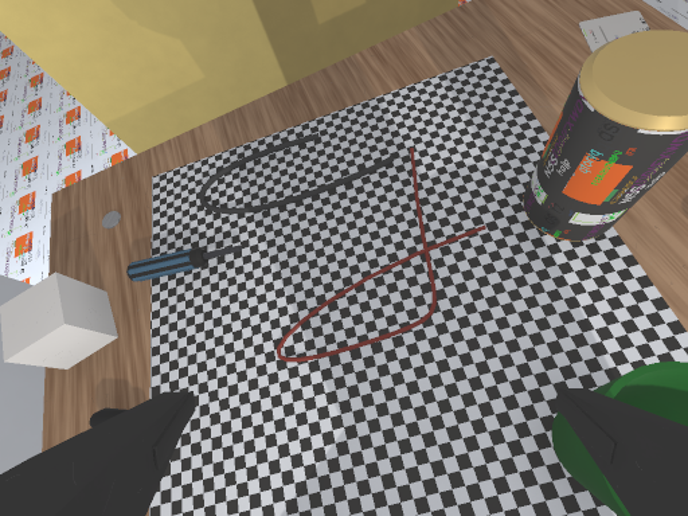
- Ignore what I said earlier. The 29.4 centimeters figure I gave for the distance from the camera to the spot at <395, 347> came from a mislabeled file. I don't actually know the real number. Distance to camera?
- ~25.8 centimeters
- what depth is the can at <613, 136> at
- ~17.2 centimeters
